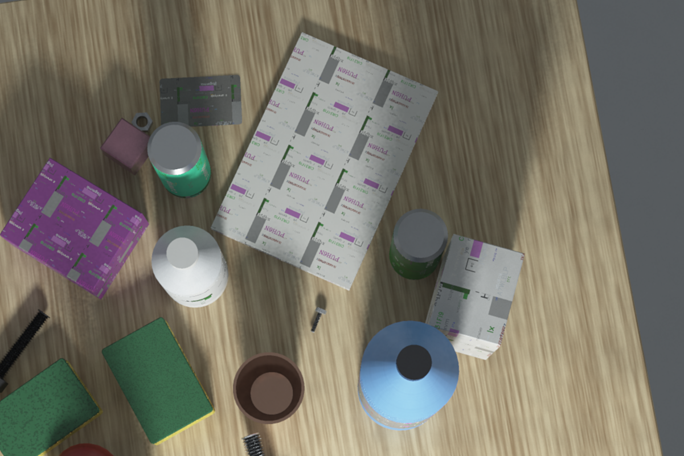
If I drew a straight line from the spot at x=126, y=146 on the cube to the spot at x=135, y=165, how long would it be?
Roughly 0.02 m
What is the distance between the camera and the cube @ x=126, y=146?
Roughly 1.7 m
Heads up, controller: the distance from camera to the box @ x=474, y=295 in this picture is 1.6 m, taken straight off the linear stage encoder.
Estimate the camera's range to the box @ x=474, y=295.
1.6 m
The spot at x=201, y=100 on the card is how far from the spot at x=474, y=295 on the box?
Roughly 0.4 m
